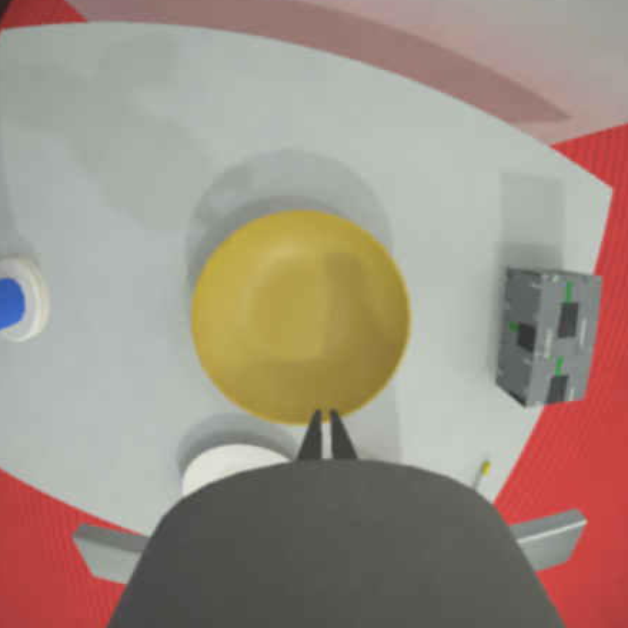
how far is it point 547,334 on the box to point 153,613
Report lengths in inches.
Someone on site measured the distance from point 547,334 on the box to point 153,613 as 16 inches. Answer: The answer is 16 inches.
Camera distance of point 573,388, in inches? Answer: 13.9 inches from the camera.
